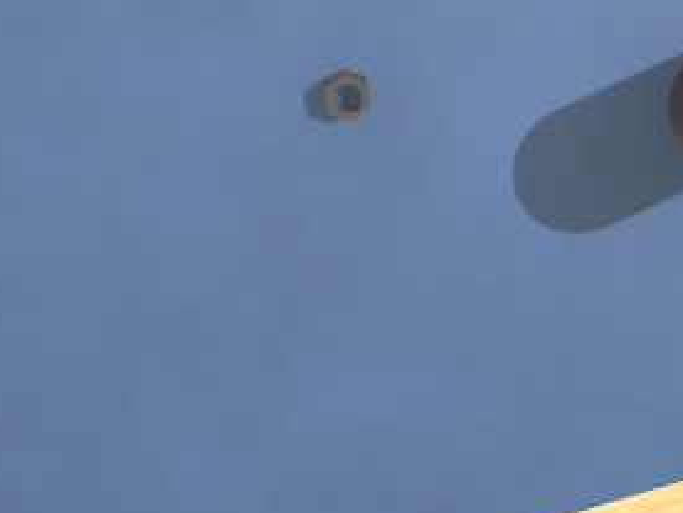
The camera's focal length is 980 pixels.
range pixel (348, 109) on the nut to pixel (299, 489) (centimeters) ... 14.3
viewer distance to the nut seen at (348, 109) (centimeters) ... 29
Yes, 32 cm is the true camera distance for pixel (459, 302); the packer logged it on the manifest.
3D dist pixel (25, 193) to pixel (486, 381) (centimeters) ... 16.1
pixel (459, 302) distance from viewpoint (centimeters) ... 32
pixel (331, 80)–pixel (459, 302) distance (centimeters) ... 8.6
